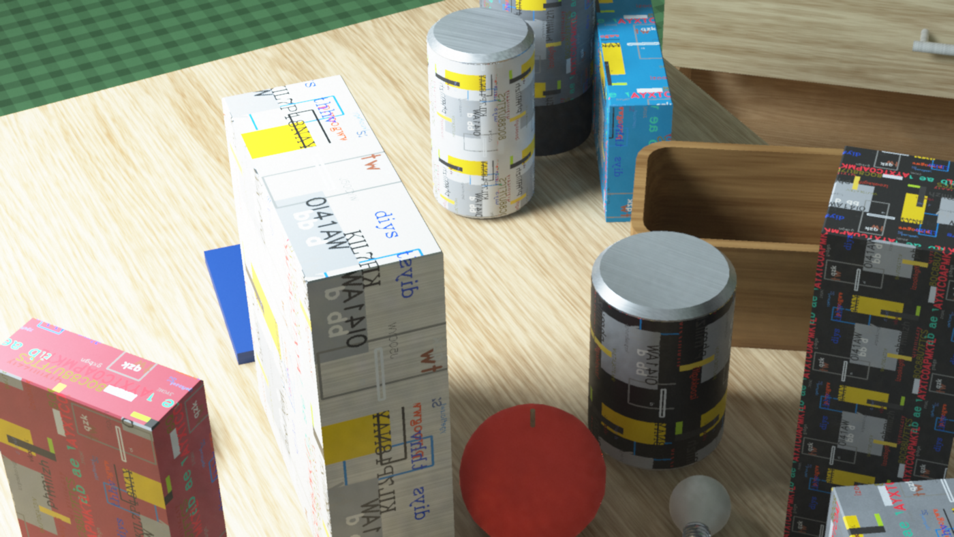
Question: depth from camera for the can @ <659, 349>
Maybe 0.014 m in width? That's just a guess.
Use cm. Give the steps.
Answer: Physical size ≈ 7.3 cm
Endpoints: (589, 345), (730, 356)
Size in pixels = √((730 - 589)² + (356 - 345)²) = 141 px
Focal length ≈ 1720 px
Depth = focal length · physical size / size in pixels = 1720 · 7.3 / 141 = 89.0 cm
